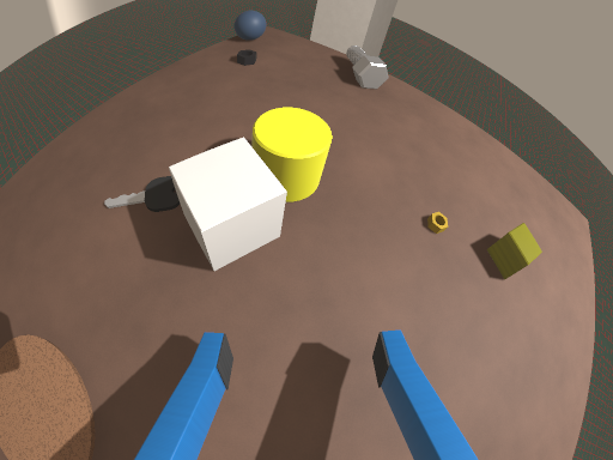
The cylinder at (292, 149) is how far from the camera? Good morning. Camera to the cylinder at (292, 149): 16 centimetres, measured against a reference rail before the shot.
16 centimetres
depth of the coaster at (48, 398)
~9.6 centimetres
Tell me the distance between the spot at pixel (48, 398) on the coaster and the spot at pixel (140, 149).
~19.4 centimetres
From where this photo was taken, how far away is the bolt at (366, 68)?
~27 centimetres
